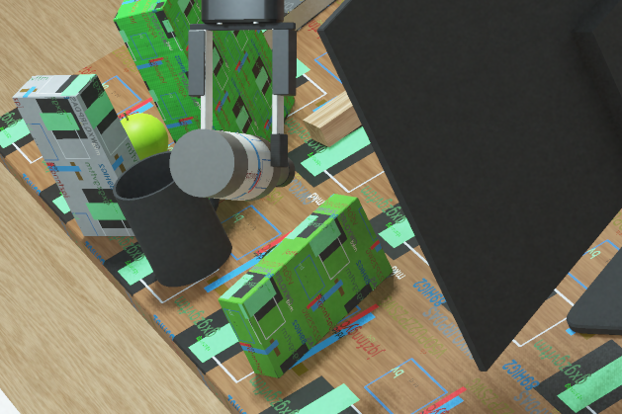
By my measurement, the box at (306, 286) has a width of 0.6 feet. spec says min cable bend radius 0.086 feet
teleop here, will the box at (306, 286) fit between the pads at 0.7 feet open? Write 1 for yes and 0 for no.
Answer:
1
